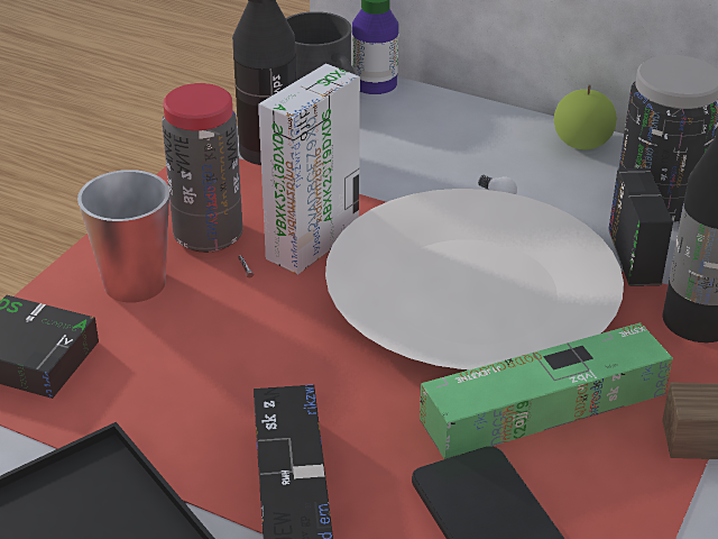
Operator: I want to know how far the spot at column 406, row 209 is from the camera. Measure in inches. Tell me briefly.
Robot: About 47.2 inches.
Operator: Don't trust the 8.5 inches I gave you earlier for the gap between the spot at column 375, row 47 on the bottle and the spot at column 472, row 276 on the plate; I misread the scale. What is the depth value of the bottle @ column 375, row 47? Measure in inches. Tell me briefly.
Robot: Depth: 54.1 inches.
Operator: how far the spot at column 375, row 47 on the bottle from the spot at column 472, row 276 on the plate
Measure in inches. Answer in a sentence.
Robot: I get 13.5 inches.
